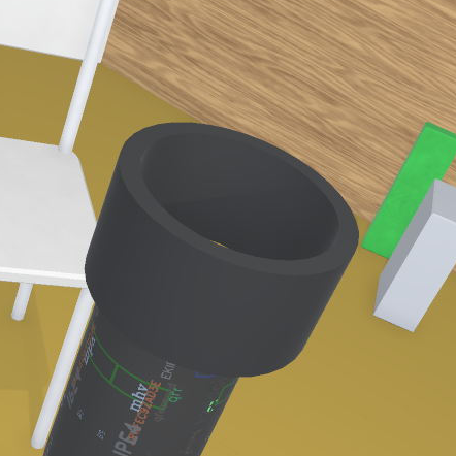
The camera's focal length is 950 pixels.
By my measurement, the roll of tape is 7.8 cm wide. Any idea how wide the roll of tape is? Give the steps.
Real size = 7.8 cm (from the question)
Answer: 7.8 cm
